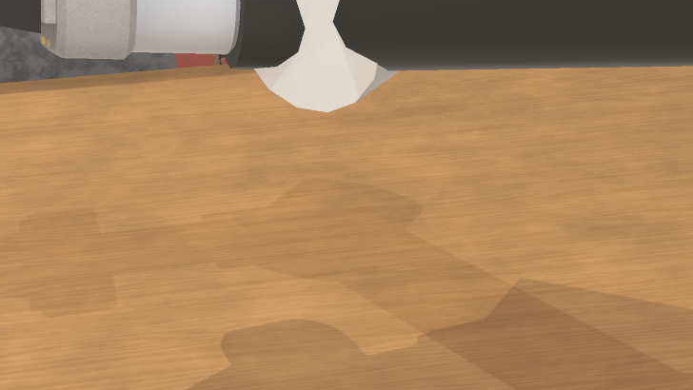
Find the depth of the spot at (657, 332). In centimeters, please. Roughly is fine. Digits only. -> 86
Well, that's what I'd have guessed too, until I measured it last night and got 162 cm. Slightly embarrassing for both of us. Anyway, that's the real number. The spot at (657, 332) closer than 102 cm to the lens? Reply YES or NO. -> NO
